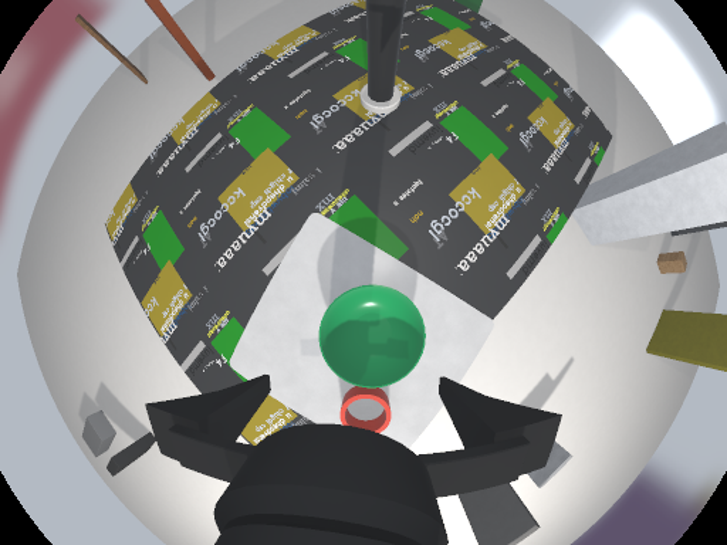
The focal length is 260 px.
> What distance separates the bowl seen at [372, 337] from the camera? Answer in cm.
46.7 cm
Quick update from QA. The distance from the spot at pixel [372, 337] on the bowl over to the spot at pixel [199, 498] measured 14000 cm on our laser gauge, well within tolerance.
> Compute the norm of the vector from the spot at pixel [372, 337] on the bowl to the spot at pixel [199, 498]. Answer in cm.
It looks closer to 251.1 cm, so I'd double-check that 14000 cm.
